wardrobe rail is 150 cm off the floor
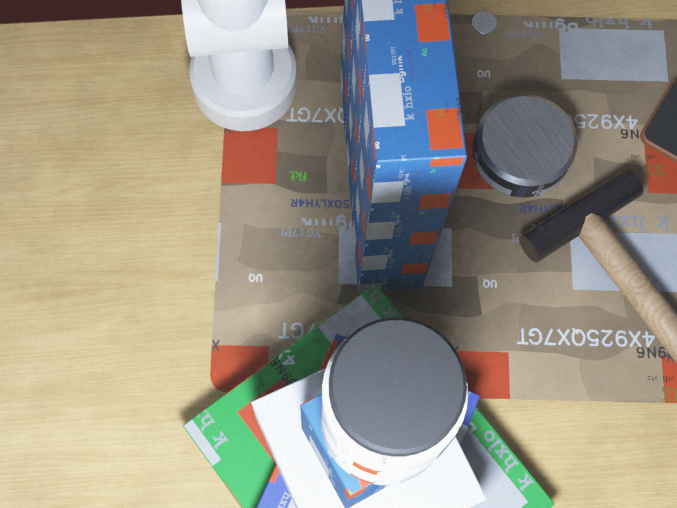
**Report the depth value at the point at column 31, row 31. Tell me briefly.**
Measured from the camera, the point at column 31, row 31 is 95.8 cm away.

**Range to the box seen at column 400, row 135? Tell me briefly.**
The box seen at column 400, row 135 sits 62.9 cm from the camera.

